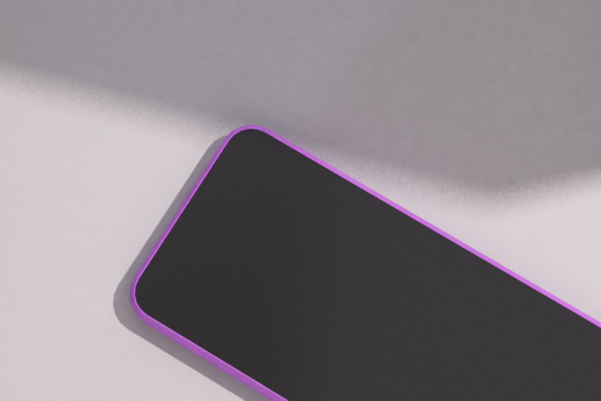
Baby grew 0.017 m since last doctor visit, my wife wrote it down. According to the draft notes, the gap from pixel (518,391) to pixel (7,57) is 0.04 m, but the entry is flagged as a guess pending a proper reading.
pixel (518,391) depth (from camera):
0.468 m
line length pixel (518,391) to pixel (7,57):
0.206 m
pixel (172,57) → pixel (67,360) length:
0.11 m
